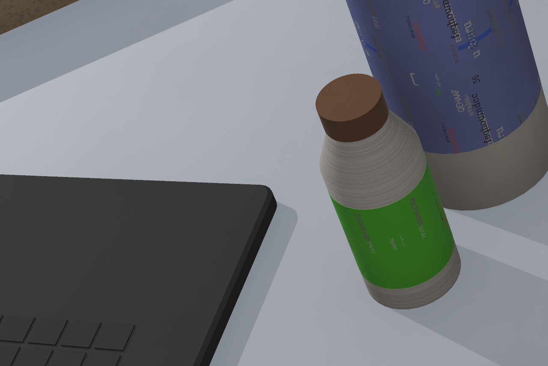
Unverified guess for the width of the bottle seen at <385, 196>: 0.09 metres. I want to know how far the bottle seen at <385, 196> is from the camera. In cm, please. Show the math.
Physical size ~ 4.6 cm
Opposite edges: (334, 208), (431, 173)
Size in the image = sqrt((431 - 334)**2 + (208 - 173)**2) = 103 px
Focal length ~ 1960 px
Distance from the camera = focal length * physical size / size in the image = 1960 * 4.6 / 103 = 87.5 cm
